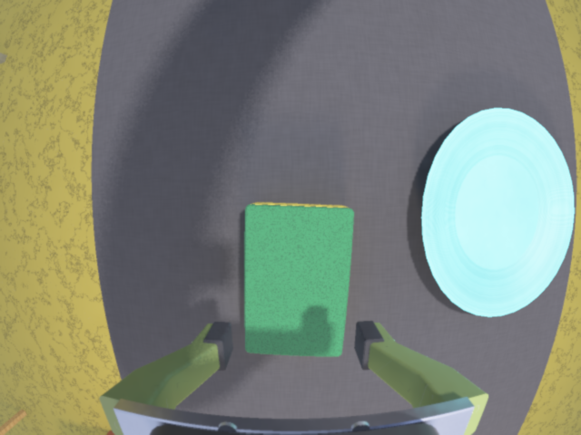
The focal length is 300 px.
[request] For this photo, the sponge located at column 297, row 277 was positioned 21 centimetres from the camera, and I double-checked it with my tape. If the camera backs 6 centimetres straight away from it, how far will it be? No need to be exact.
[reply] 27 centimetres
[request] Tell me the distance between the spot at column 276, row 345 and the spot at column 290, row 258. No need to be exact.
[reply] 7 centimetres
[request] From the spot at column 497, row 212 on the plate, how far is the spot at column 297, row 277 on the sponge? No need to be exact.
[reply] 19 centimetres
